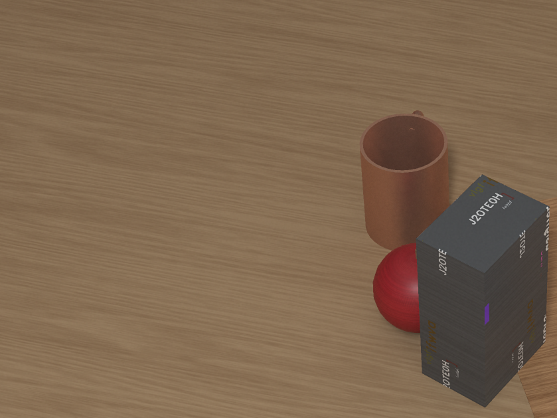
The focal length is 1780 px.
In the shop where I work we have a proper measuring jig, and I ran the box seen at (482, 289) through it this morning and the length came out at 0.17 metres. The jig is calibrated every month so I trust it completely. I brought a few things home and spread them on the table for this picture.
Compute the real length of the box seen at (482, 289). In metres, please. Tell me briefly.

You said it's 0.17 metres.

